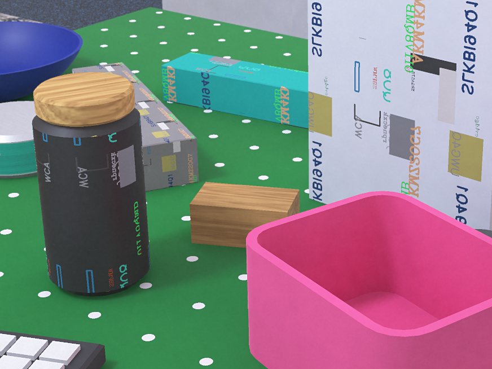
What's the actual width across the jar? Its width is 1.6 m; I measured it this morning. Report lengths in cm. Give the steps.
1.6 m can't be right, so I'll go by the picture.
Depth ≈ 66.7 cm
Edge pixels: (38, 188), (144, 180)
Span in the image = √((144 − 38)² + (188 − 180)²) = 106 px
Focal length ≈ 1110 px
Physical span = depth × span in the image / focal length = 66.7 × 106 / 1110 = 6.4 cm
